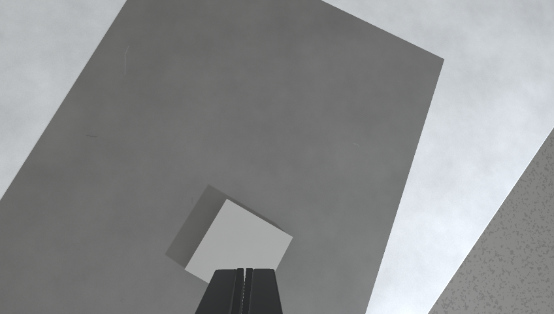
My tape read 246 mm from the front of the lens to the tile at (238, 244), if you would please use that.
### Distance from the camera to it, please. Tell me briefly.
The range from the camera to the tile at (238, 244) is 246 mm.

